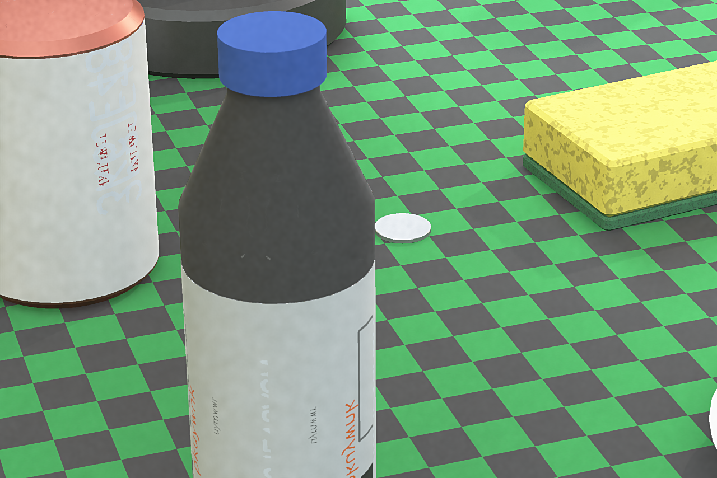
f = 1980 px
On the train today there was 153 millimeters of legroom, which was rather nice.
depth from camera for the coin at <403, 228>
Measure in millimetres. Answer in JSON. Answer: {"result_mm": 809}
